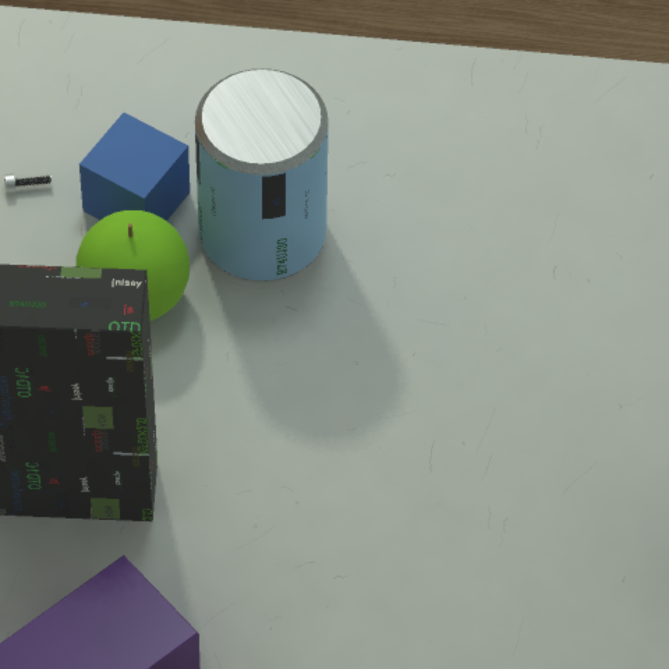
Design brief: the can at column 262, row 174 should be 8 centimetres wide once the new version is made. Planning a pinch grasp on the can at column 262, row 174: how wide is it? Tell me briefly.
Looks like 7 centimetres.
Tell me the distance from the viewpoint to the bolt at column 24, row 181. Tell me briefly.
203 centimetres from the camera.
